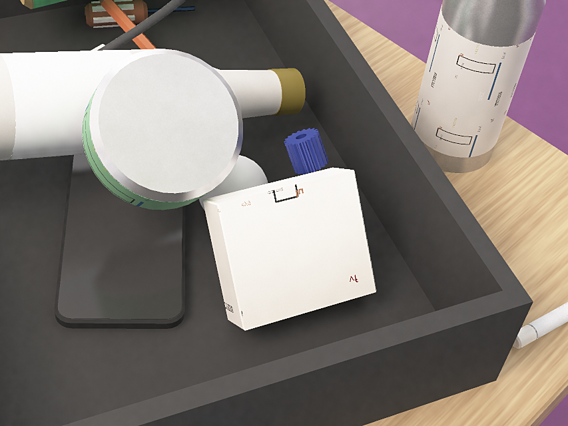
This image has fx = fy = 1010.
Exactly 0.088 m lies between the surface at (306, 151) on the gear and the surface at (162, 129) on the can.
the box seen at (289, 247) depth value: 0.553 m.
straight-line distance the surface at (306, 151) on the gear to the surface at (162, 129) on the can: 0.088 m.
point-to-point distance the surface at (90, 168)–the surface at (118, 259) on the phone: 0.075 m.
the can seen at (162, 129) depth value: 0.54 m.
